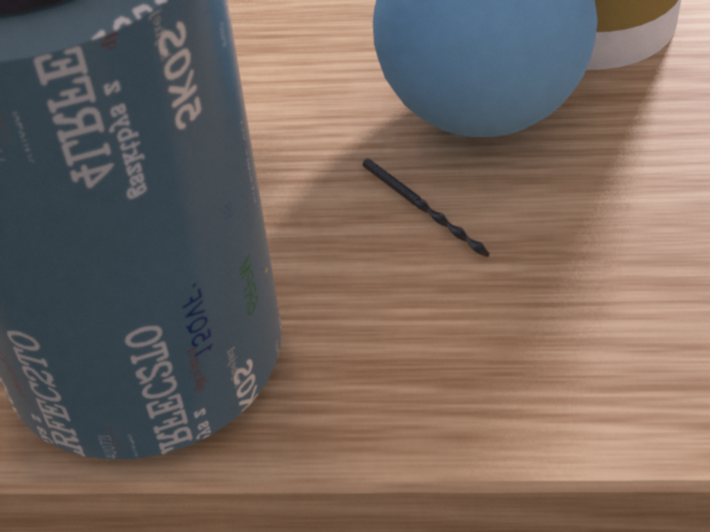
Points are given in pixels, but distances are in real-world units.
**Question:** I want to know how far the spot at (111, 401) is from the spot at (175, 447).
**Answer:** 25 mm

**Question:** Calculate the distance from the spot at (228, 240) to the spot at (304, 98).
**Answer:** 139 mm

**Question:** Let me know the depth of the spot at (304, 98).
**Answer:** 375 mm

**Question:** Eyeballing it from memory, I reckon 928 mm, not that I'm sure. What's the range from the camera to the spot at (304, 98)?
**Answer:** 375 mm

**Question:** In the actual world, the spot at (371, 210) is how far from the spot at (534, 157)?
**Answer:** 54 mm

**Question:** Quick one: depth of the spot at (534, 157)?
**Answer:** 348 mm

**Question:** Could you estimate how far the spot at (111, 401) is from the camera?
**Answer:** 257 mm

